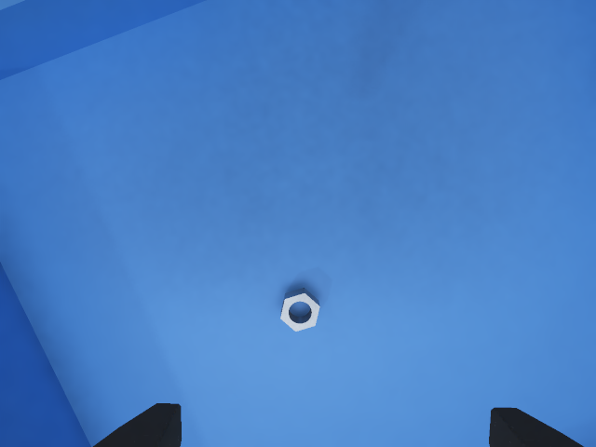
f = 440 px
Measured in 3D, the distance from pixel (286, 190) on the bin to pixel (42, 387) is 14 centimeters.
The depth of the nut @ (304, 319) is 20.1 centimeters.
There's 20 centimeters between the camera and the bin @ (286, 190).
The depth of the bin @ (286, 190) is 20 centimeters.
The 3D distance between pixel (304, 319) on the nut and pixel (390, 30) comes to 13.4 centimeters.
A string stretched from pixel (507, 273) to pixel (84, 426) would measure 21.7 centimeters.
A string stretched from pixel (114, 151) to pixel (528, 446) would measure 18.5 centimeters.
